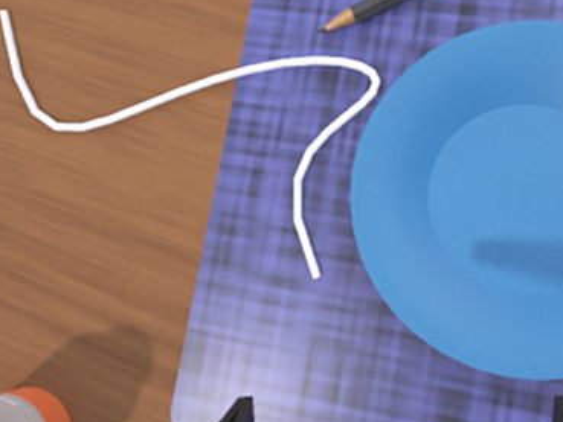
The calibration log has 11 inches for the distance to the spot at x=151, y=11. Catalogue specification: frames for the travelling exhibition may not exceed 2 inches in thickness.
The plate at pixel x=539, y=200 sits 8 inches from the camera.
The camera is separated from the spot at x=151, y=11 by 11 inches.
